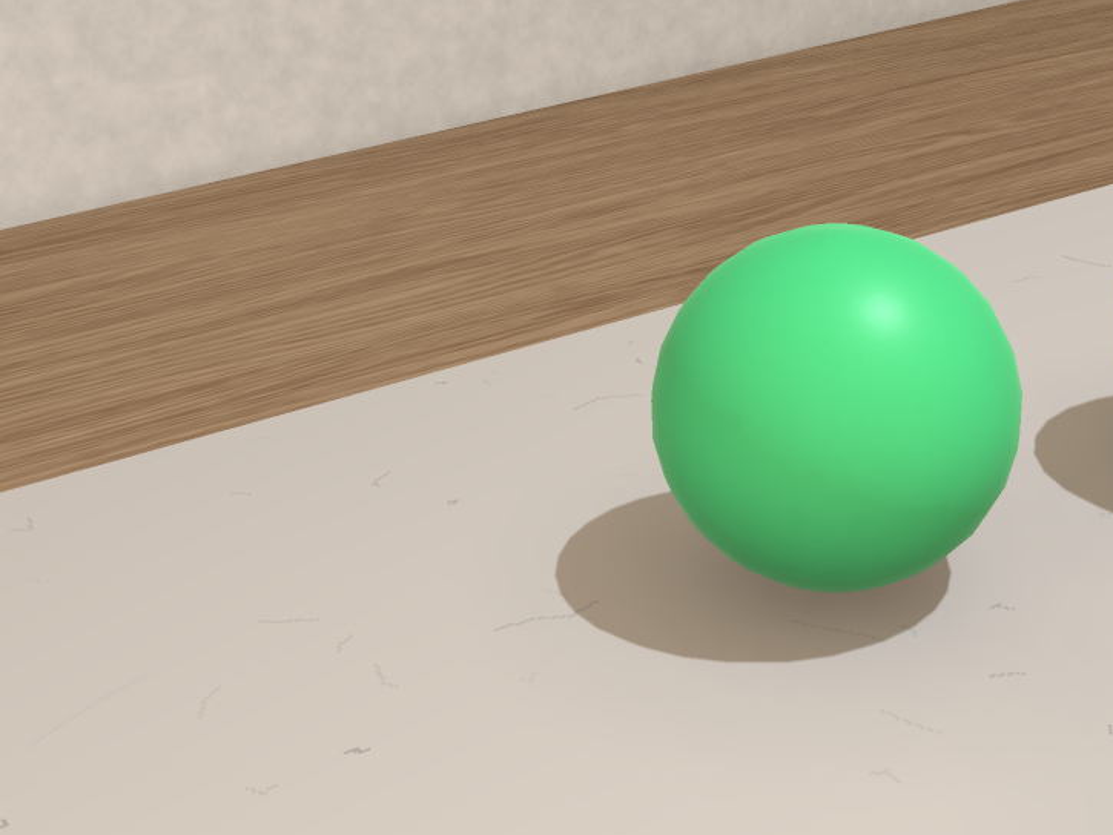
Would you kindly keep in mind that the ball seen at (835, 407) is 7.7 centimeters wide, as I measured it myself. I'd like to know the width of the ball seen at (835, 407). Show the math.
Real span ≈ 7.7 cm (your figure)
Answer: 7.7 cm
